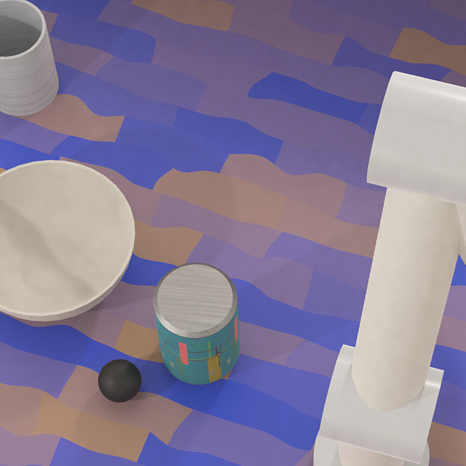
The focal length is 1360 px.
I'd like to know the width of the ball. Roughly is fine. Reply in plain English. It's about 0.04m across.
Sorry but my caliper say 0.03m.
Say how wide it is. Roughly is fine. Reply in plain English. 0.03m, going by the figure you gave.
